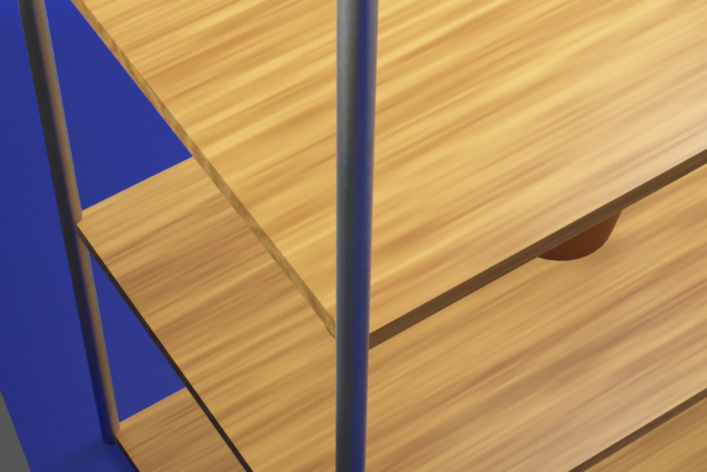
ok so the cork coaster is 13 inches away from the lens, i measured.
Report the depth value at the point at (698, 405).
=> ~44.8 inches
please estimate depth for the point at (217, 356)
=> ~35.7 inches
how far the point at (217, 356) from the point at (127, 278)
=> ~2.6 inches
